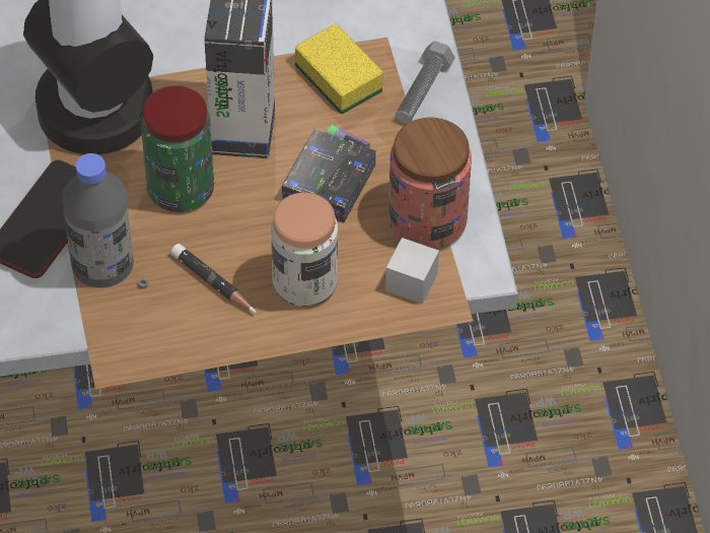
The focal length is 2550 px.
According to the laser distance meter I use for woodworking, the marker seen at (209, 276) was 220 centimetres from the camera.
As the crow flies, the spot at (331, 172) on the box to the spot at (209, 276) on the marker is 15 centimetres.
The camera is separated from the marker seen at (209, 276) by 220 centimetres.
